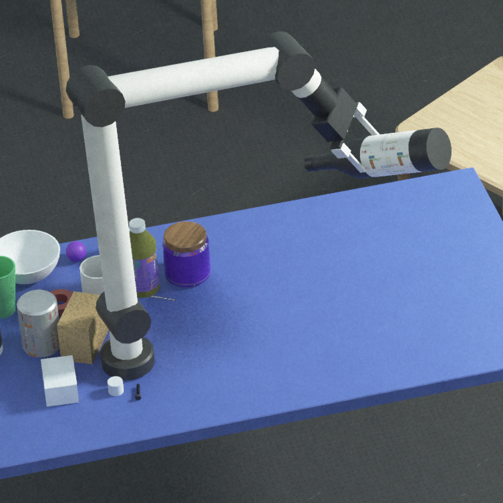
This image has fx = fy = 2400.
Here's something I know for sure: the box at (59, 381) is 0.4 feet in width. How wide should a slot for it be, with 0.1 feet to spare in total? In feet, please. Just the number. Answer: 0.5
